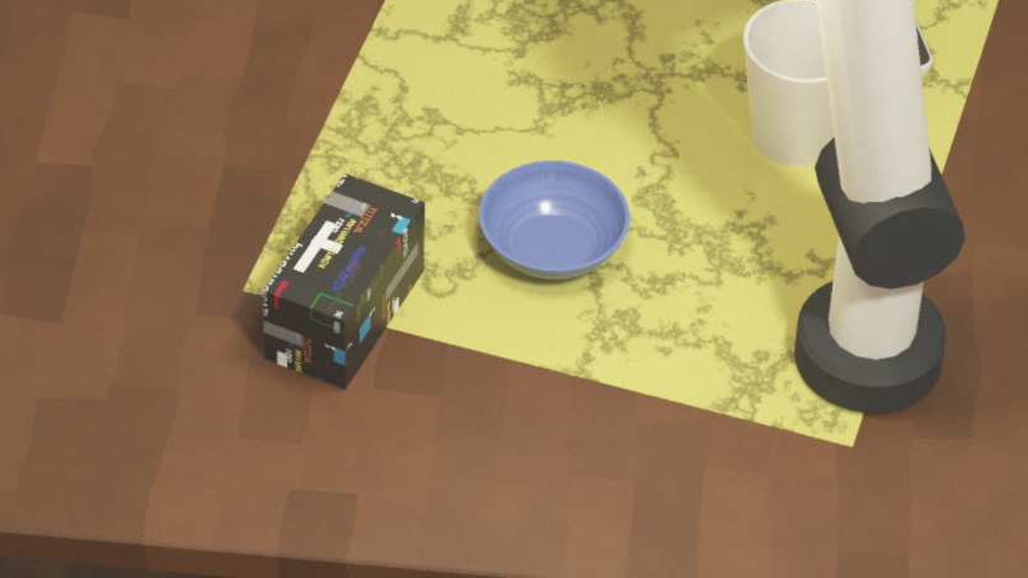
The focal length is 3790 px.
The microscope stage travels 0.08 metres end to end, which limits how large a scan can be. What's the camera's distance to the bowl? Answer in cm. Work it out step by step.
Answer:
Physical span ≈ 10.2 cm
Edge pixels: (479, 220), (628, 220)
Span in the image = 628 − 479 = 149 px
Depth = focal length × physical span ÷ span in the image = 3790 × 10.2 ÷ 149 = 259.4 cm
